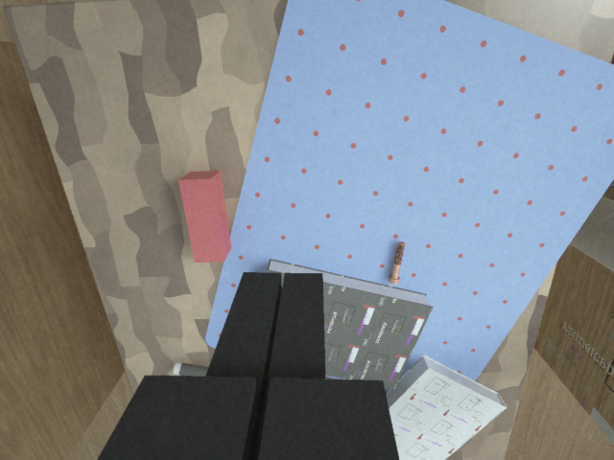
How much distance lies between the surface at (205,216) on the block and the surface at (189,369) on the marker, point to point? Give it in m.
Approximately 0.226 m.
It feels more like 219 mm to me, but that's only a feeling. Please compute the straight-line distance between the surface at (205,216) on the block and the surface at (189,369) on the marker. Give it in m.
Approximately 0.226 m.
